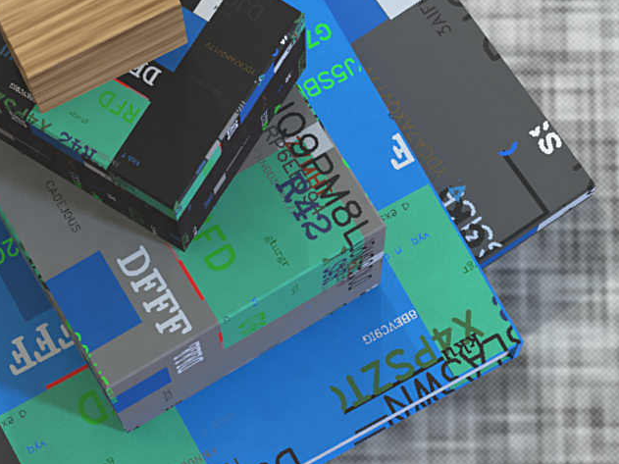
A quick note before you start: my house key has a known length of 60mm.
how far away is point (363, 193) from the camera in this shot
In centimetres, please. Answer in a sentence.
Its depth is about 69.4 centimetres.
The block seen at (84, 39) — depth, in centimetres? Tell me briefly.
About 61.9 centimetres from the camera.
